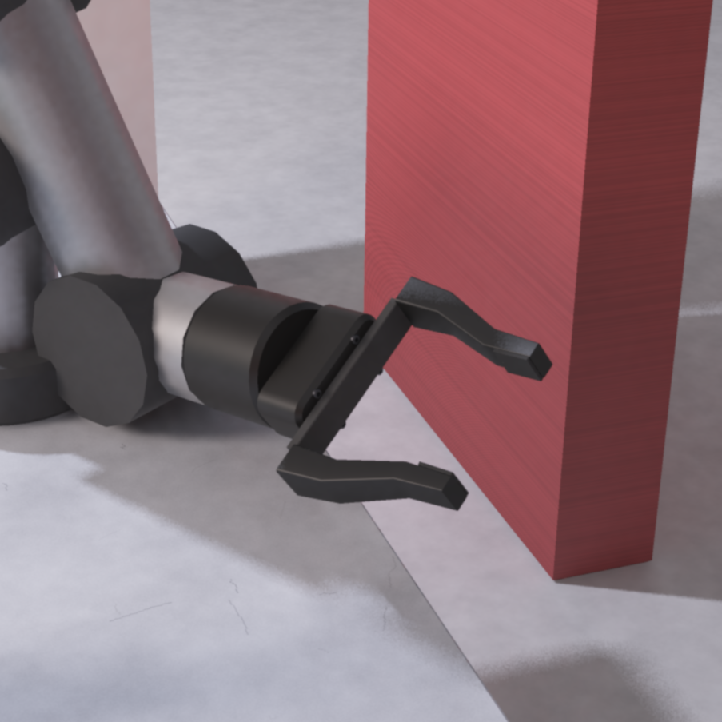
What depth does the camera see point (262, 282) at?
277.3 cm
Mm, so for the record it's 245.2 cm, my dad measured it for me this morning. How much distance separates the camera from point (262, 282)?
245.2 cm
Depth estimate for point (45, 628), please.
68 cm
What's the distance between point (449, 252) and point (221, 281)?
111.8 cm
